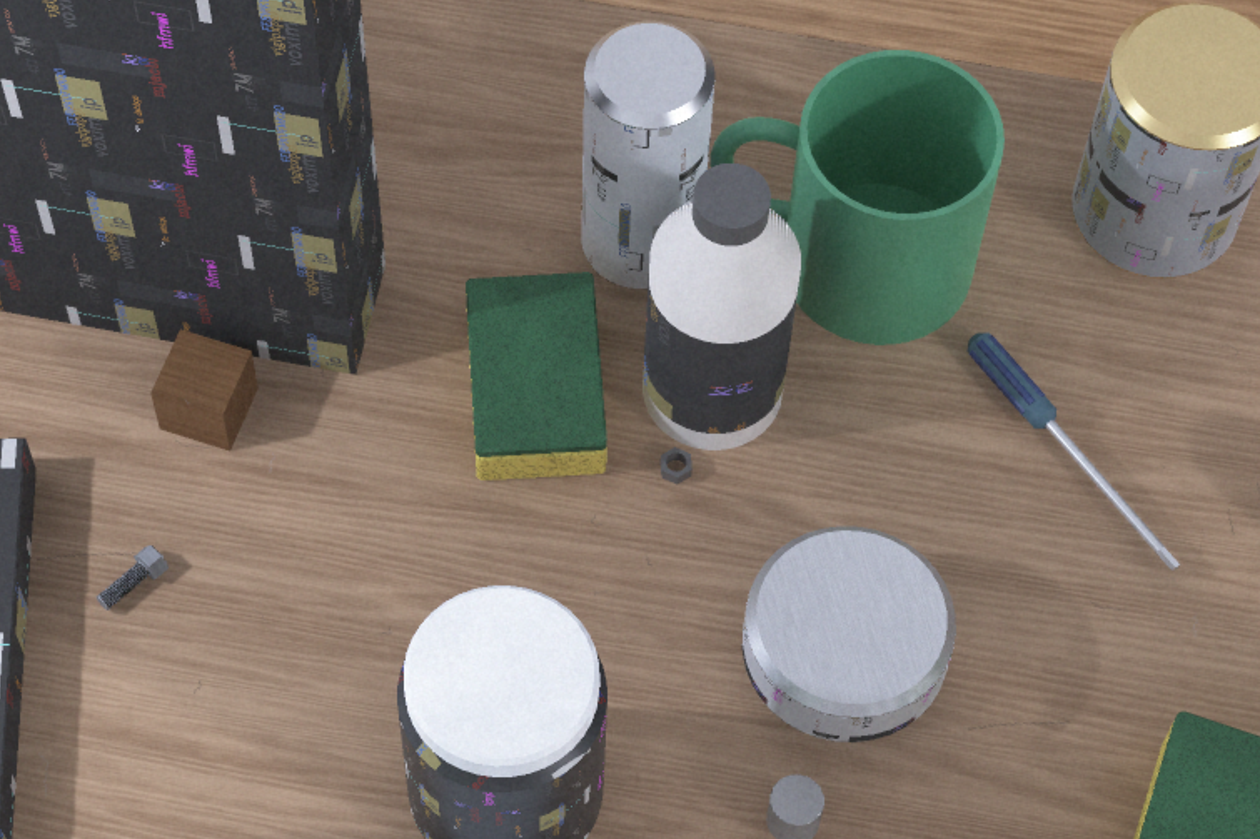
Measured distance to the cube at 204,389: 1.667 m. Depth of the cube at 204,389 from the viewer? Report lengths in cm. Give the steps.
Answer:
Depth = 166.7 cm (given)
So the depth is 166.7 cm.
